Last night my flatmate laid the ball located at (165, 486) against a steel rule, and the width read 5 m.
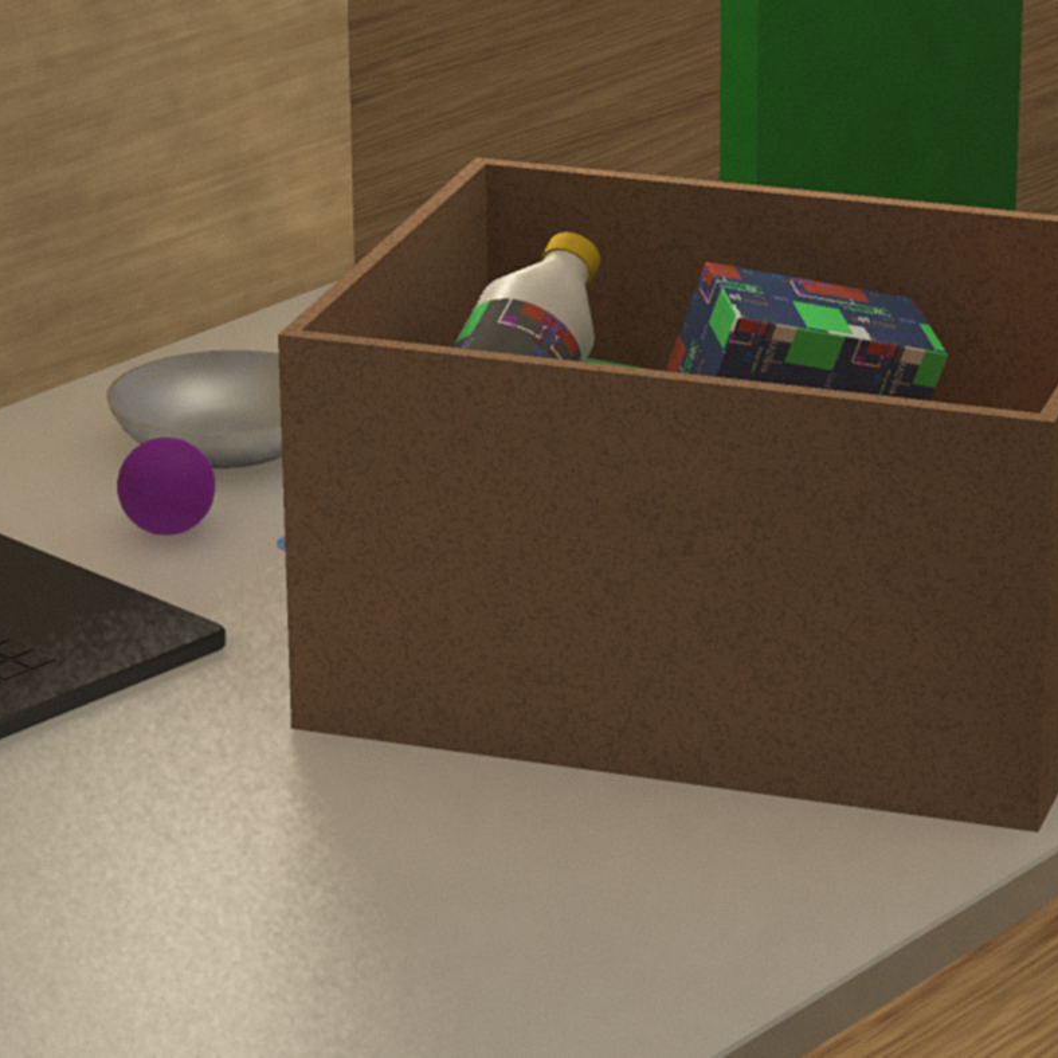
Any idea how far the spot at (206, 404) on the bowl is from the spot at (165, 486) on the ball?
Roughly 20 cm
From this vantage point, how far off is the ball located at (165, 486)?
Roughly 256 cm
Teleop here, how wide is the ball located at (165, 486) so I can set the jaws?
It looks closer to 5 cm, so I'd double-check that 5 m.
